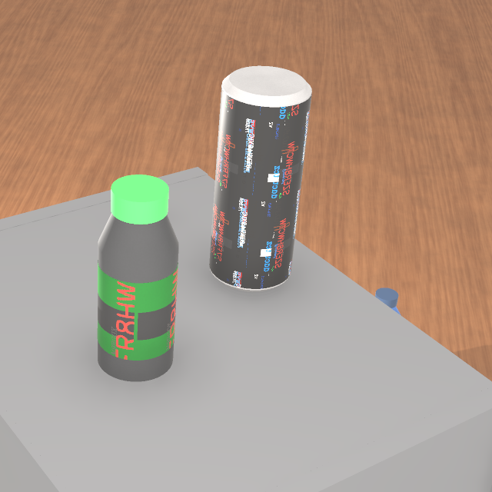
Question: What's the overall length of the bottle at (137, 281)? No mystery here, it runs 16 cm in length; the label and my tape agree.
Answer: 16 cm

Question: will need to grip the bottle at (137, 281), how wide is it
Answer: 5.8 cm

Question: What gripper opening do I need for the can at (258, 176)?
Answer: 7.1 cm

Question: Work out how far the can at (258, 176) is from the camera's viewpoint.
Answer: 86.5 cm

